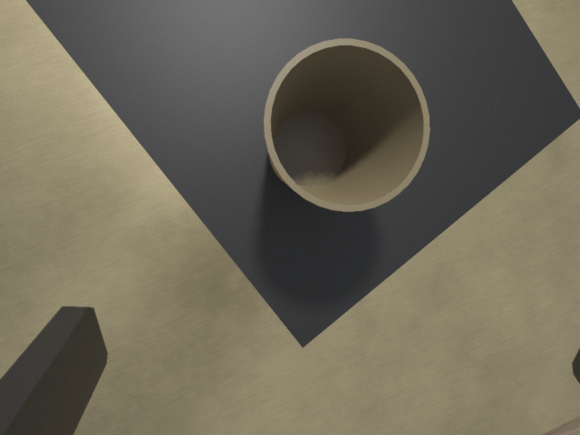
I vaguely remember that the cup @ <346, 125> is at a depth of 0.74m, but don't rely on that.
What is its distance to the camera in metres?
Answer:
That's 0.266 metres.
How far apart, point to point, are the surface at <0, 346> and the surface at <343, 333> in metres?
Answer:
Close to 0.213 metres.
